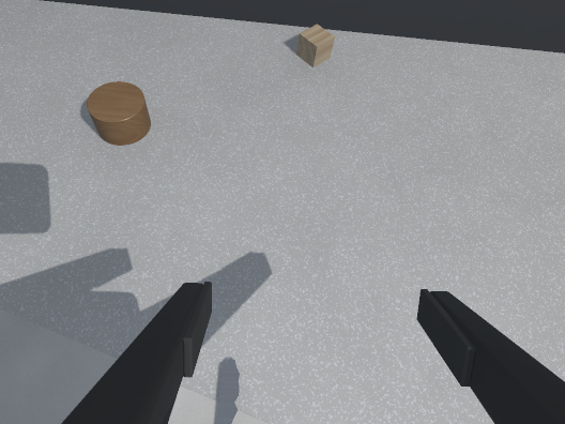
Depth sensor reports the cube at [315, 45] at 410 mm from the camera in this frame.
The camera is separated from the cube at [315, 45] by 410 mm.
